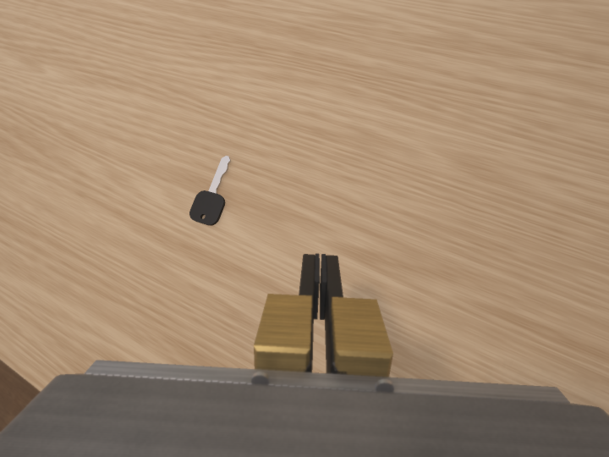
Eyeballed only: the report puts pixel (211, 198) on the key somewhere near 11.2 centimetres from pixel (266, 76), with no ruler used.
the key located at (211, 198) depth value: 23.8 centimetres
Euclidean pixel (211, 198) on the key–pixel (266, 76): 11.4 centimetres
